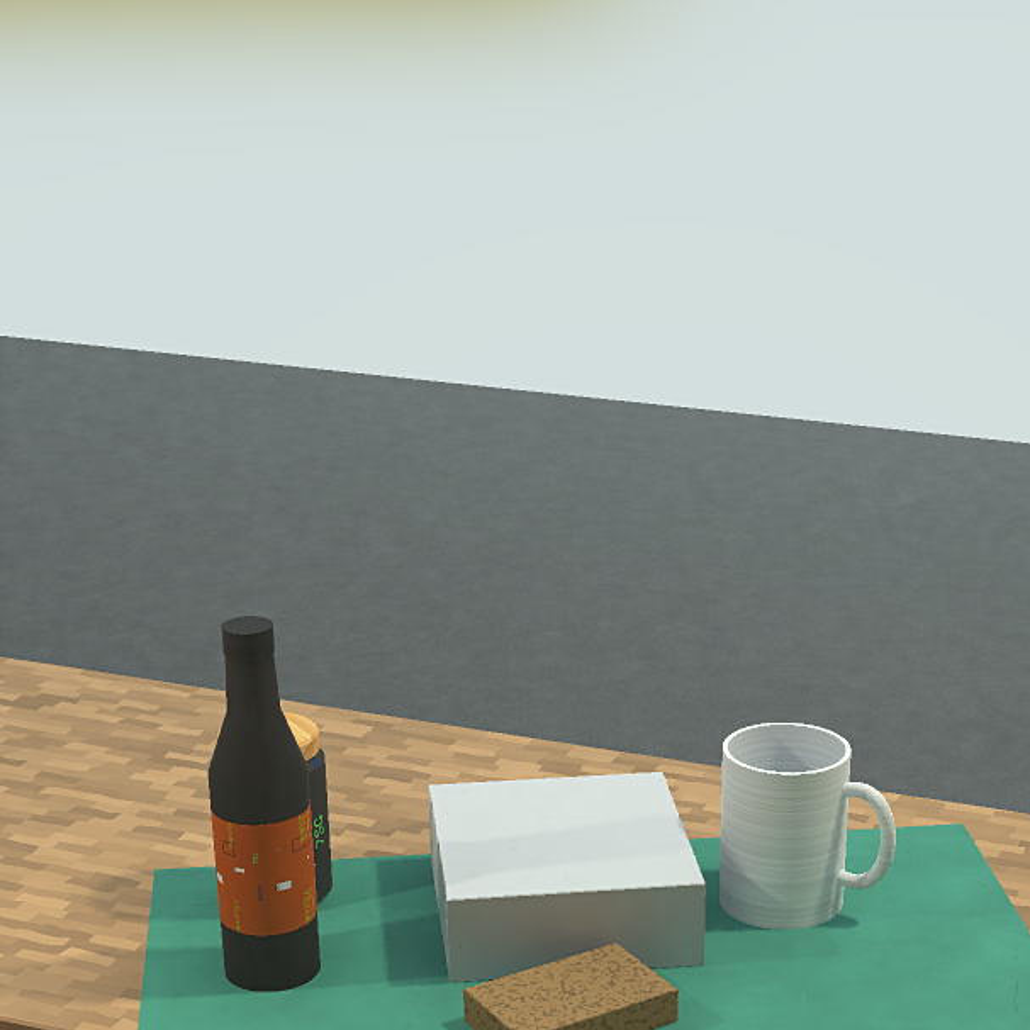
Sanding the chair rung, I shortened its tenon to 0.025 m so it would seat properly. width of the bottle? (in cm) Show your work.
Depth ~ 138.2 cm
Opposite edges: (210, 807), (310, 800)
Size in the image = sqrt((310 - 210)**2 + (807 - 800)**2) = 100 px
Focal length ~ 2290 px
True size = depth * size in the image / focal length = 138.2 * 100 / 2290 = 6.0 cm
